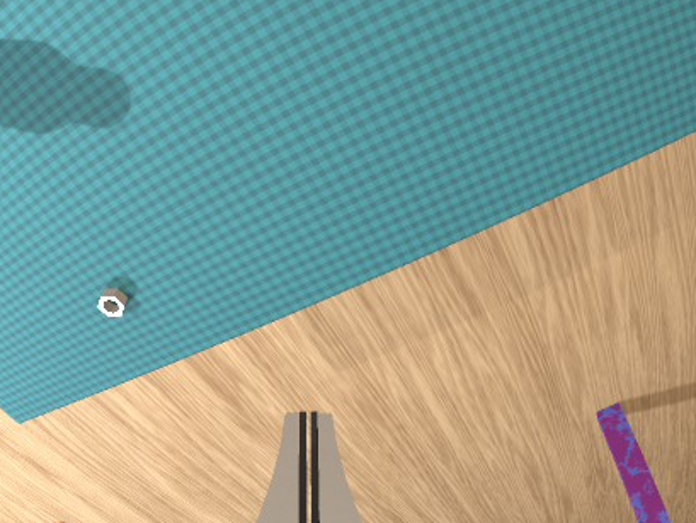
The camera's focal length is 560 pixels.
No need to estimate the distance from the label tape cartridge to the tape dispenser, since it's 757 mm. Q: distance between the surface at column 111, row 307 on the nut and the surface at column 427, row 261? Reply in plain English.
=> It comes to 845 mm.
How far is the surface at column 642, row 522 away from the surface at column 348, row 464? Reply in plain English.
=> ~852 mm
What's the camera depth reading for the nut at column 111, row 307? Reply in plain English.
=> I'd say 403 mm.
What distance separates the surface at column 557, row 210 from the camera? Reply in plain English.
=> 1118 mm.
